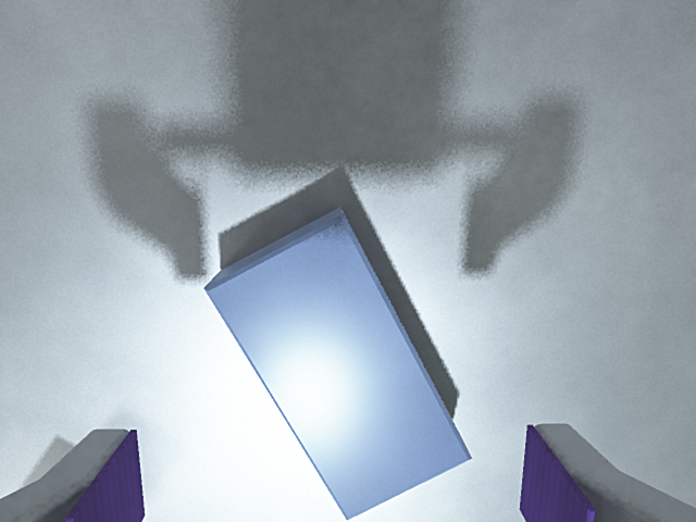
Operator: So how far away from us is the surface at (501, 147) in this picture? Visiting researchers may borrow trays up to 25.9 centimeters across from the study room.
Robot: Approximately 16.7 centimeters.
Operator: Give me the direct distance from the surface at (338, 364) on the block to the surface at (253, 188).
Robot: Close to 6.6 centimeters.
